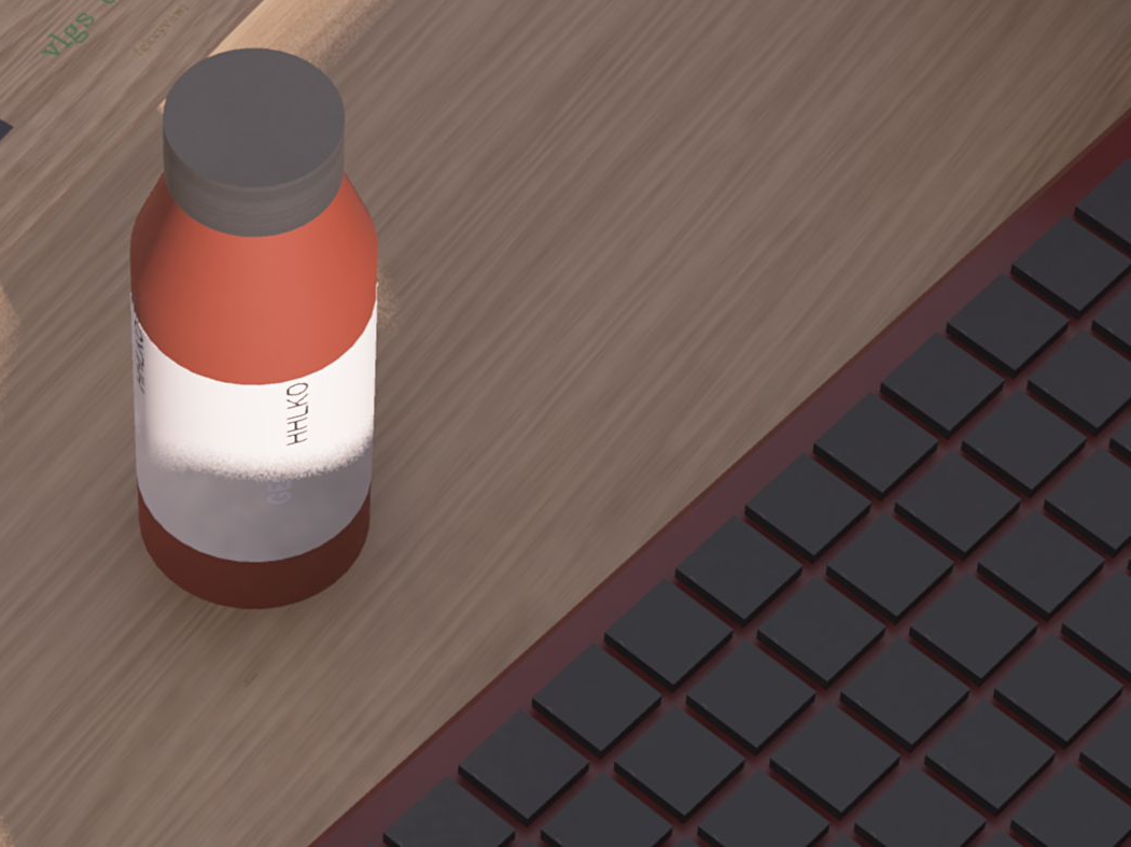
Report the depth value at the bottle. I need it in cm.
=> approx. 85.7 cm
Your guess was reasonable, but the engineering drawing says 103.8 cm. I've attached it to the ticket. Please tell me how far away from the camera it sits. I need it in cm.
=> 103.8 cm
